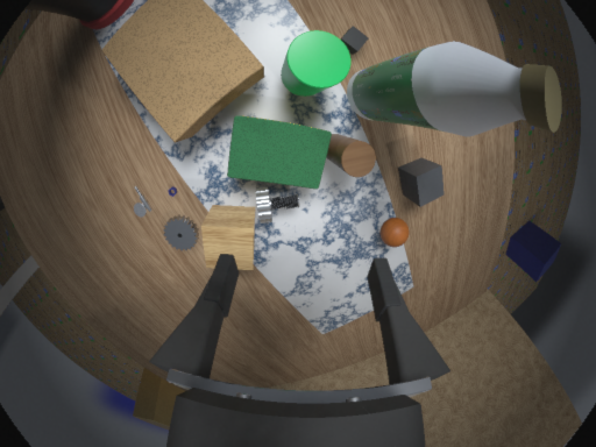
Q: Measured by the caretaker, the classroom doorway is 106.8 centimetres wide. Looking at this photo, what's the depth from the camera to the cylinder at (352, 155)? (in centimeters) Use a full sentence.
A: The camera is separated from the cylinder at (352, 155) by 16.4 centimetres.
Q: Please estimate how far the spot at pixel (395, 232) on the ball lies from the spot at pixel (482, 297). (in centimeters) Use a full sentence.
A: From the spot at pixel (395, 232) on the ball to the spot at pixel (482, 297) it is 53.7 centimetres.
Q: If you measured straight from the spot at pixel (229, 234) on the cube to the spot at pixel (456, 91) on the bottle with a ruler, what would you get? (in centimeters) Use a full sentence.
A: Between the spot at pixel (229, 234) on the cube and the spot at pixel (456, 91) on the bottle, the distance is 20.8 centimetres.
